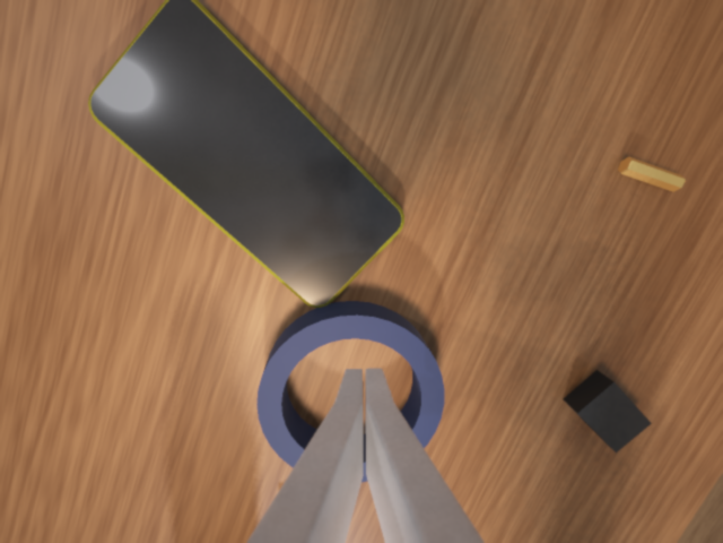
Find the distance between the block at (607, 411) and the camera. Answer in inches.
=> 9.1 in
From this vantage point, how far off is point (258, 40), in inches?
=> 7.2 in
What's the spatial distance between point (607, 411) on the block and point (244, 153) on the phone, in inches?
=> 10 in
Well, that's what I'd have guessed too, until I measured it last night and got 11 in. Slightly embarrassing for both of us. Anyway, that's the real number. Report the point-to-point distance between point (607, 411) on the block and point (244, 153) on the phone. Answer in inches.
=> 11 in
